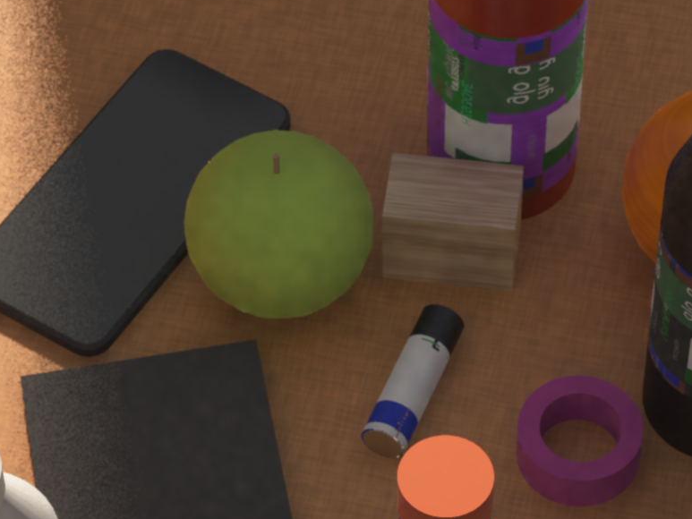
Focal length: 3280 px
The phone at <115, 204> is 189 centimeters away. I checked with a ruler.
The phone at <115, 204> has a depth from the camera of 189 centimeters.
